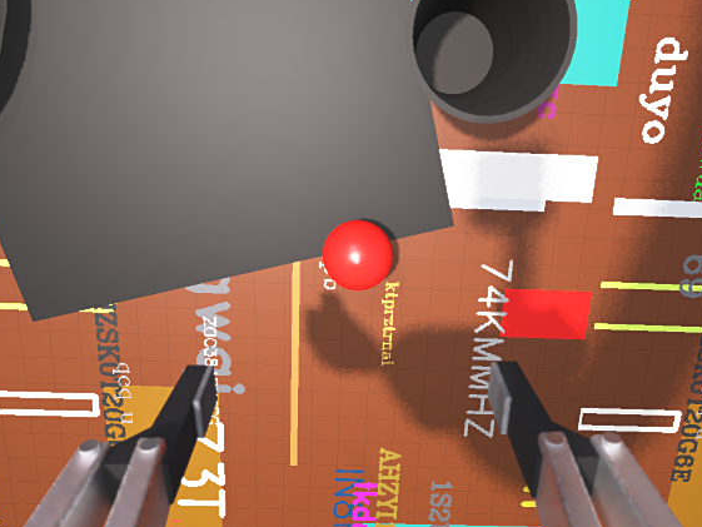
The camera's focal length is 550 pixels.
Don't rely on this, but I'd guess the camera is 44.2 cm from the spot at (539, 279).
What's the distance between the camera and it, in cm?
About 33.8 cm.
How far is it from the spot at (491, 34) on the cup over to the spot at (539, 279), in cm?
About 14.6 cm.
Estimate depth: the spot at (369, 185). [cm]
It's 32.2 cm away.
